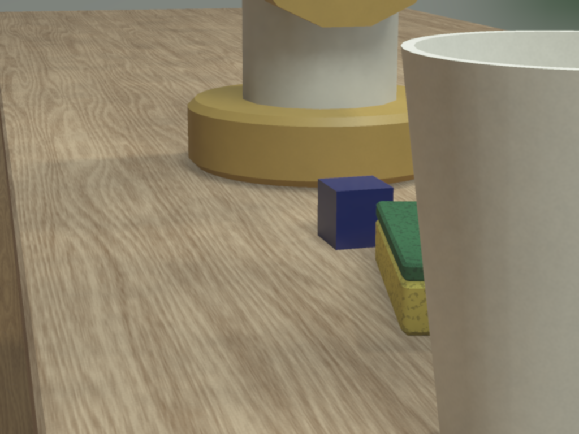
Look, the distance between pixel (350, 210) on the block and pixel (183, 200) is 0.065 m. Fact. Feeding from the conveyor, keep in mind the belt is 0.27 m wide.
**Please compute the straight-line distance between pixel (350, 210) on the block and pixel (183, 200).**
0.065 m

